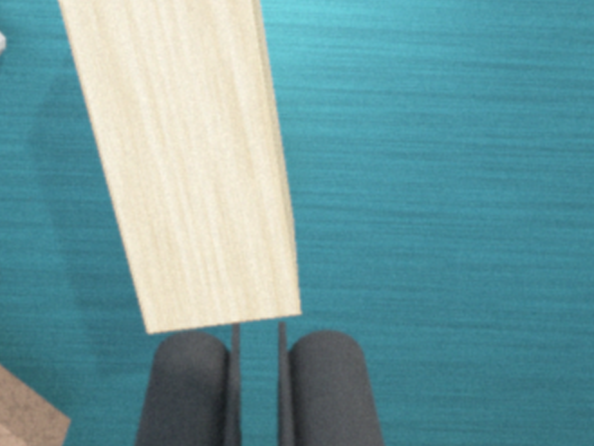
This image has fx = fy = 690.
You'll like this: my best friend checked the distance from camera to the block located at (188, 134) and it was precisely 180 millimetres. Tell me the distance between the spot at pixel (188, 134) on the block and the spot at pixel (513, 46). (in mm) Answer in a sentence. The straight-line distance between the spot at pixel (188, 134) on the block and the spot at pixel (513, 46) is 125 millimetres.
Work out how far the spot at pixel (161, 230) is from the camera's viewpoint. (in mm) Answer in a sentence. The spot at pixel (161, 230) is at a depth of 193 millimetres.
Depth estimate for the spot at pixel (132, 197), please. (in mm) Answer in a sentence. In camera coordinates, the spot at pixel (132, 197) has a depth of 188 millimetres.
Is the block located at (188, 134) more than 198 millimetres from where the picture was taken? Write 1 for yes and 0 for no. 0
